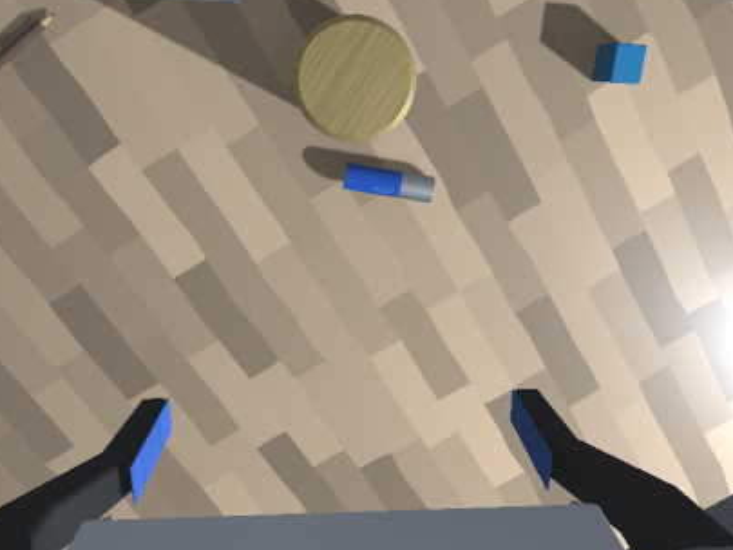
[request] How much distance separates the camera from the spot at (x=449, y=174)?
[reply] 479 millimeters
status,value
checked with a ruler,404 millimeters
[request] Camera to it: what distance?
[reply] 404 millimeters
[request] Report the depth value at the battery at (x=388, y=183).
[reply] 385 millimeters
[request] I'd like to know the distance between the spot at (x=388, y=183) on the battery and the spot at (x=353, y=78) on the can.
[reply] 103 millimeters
